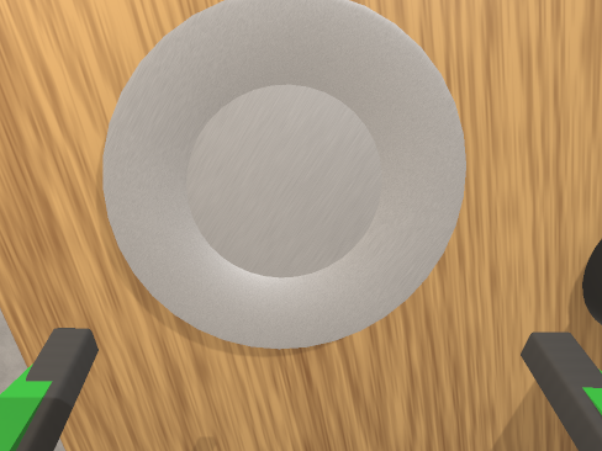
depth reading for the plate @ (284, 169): 22.4 cm.
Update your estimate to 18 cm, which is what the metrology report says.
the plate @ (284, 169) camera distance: 18 cm.
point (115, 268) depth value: 18.7 cm.
